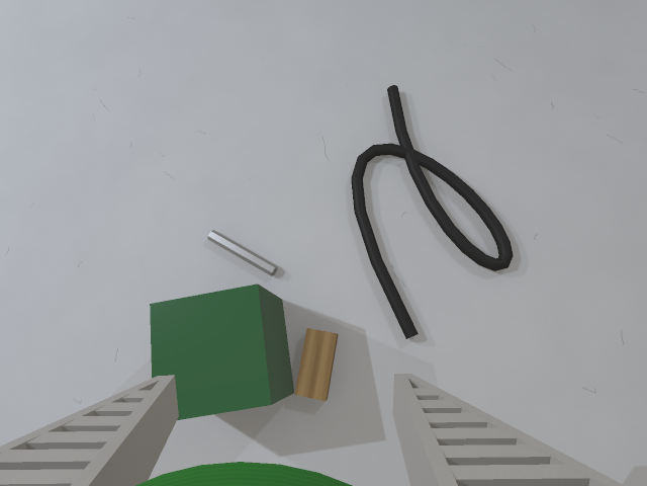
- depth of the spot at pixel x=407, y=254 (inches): 8.4
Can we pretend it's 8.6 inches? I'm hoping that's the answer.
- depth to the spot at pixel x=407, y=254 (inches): 8.4
